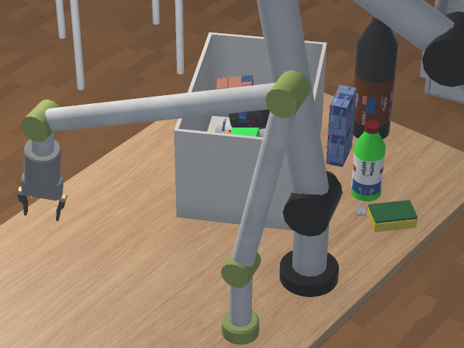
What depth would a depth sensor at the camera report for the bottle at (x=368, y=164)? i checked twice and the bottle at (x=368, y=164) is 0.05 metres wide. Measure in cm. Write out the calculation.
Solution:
Real size ≈ 5.0 cm (from the question)
Edges: (353, 159), (384, 162)
Size in the image = sqrt((384 - 353)^2 + (162 - 159)^2) = 31 px
Focal length ≈ 1250 px
Distance from the camera = focal length * real size / size in the image = 1250 * 5.0 / 31 = 201.6 cm
